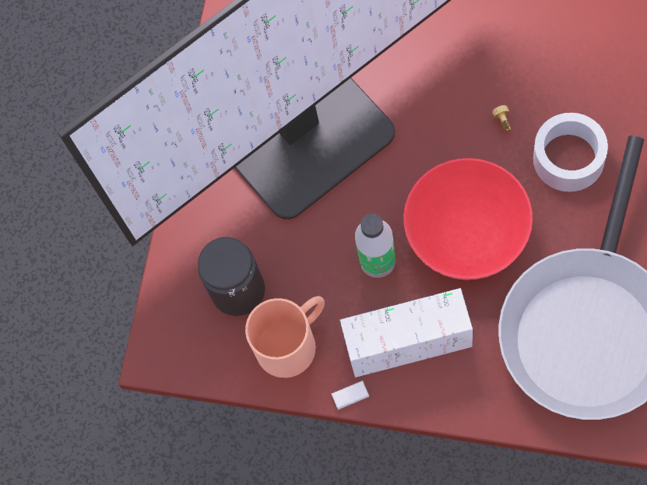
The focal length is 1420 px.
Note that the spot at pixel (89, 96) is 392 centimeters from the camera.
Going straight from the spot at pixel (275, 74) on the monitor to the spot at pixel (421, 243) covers 45 centimeters.
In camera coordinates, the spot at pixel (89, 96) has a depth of 392 centimeters.
